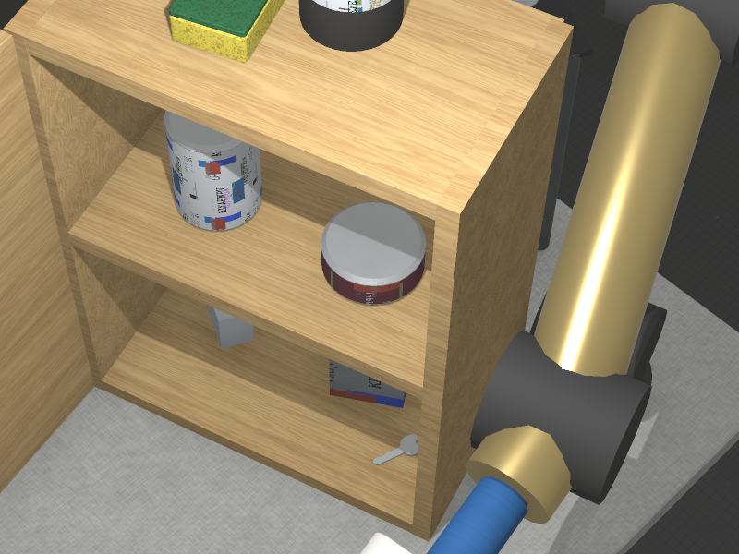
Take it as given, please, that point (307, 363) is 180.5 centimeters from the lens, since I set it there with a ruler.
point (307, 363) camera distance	180.5 centimeters
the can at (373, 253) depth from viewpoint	151.3 centimeters
